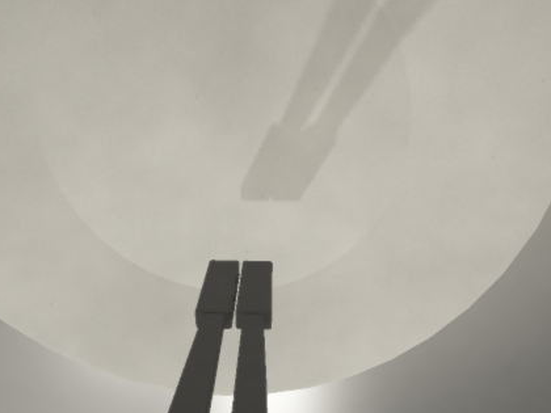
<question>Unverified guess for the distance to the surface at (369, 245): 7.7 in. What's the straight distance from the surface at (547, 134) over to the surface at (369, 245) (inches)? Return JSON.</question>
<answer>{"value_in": 2.8}</answer>
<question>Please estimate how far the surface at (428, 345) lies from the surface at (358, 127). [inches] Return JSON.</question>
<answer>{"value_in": 4.7}</answer>
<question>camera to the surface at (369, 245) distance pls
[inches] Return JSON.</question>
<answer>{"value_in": 6.1}</answer>
